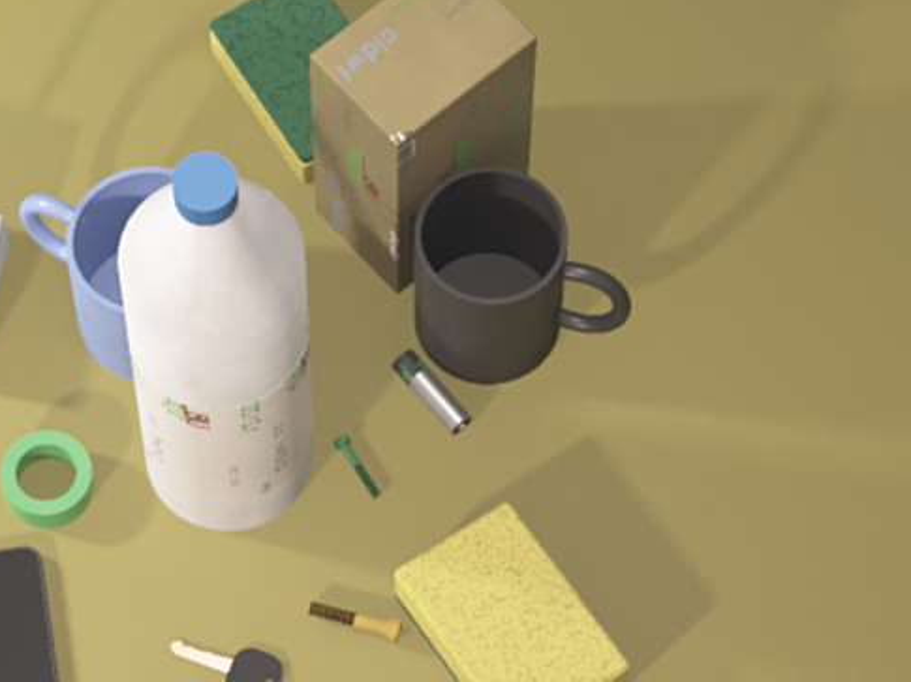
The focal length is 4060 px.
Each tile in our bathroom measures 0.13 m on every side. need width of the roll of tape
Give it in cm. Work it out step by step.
Depth ≈ 209.2 cm
Opposite edges: (4, 488), (91, 470)
Span in the image = √((91 − 4)² + (488 − 470)²) = 89 px
True span = depth × span in the image ÷ focal length = 209.2 × 89 ÷ 4060 = 4.6 cm
